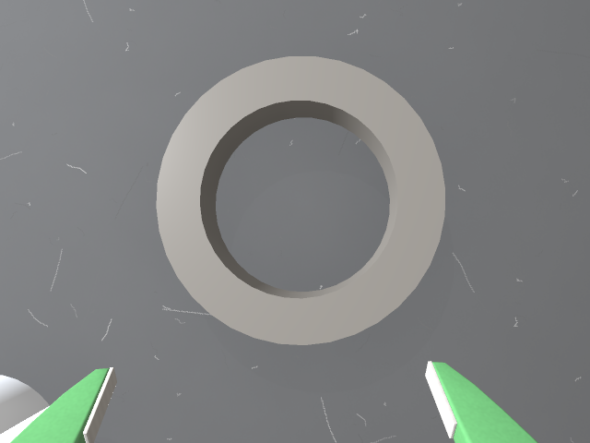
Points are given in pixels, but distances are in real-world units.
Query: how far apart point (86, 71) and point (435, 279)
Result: About 182 millimeters.
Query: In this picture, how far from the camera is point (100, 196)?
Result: About 205 millimeters.
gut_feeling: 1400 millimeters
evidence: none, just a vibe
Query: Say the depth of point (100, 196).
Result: About 205 millimeters.
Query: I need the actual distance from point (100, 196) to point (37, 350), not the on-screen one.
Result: About 74 millimeters.
